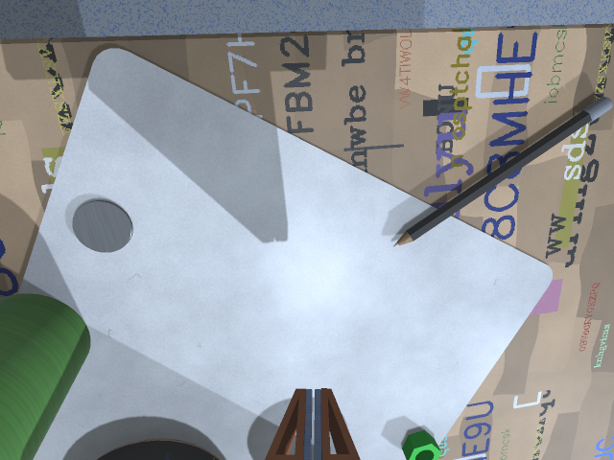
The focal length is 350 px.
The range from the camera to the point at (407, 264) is 18.3 centimetres.
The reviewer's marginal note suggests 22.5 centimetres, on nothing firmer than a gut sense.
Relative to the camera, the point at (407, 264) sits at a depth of 18.3 centimetres.
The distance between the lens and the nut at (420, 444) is 21.2 centimetres.
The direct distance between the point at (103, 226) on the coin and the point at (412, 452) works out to 21.2 centimetres.
